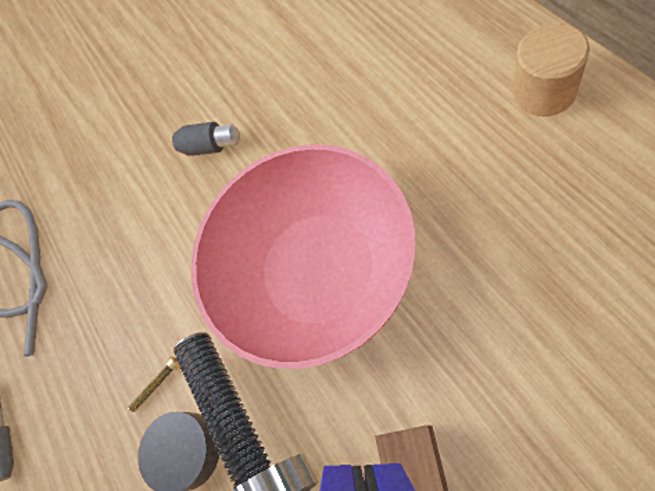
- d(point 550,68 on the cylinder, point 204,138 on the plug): 20 cm
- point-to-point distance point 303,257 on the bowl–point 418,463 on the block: 12 cm
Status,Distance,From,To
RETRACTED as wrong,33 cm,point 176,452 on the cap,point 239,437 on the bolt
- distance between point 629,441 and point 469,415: 7 cm
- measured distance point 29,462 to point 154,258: 13 cm
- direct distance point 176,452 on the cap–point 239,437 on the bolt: 4 cm
